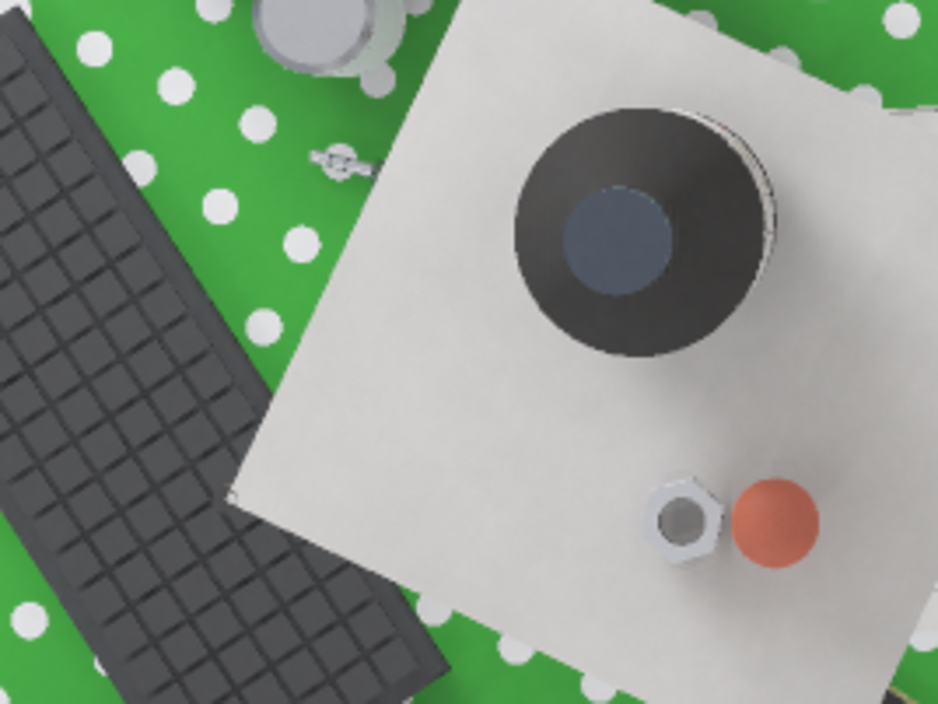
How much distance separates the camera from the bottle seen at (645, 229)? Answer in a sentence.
The depth is 1.35 metres.

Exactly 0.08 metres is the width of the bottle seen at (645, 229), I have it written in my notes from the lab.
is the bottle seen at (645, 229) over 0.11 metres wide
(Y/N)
N

